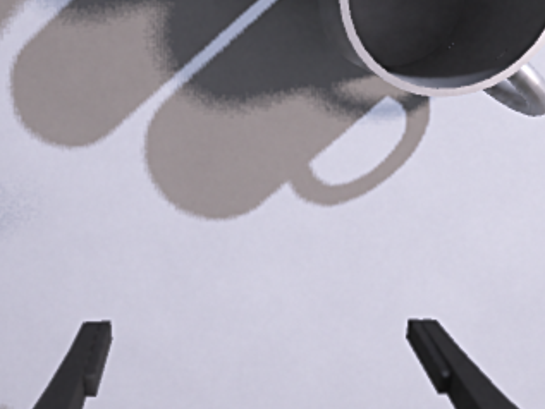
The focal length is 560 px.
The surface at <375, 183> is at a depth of 34.1 cm.
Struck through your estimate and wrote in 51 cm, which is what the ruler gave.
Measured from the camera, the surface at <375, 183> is 51 cm away.
